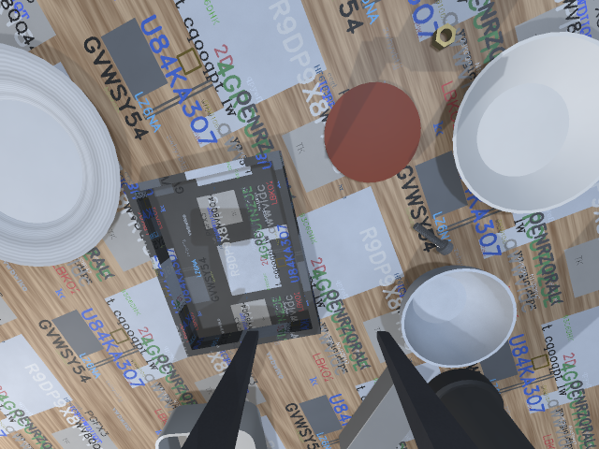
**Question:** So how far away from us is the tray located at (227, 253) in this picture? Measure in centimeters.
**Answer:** 29.7 cm.

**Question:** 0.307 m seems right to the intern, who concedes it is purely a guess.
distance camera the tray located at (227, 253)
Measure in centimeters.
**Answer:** 29.7 cm.

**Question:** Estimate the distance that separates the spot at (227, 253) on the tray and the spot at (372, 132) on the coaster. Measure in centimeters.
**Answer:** 19.5 cm.

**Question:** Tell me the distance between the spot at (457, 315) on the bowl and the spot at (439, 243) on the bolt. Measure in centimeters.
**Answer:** 9.4 cm.

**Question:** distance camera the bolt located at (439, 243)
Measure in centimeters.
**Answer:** 27.9 cm.

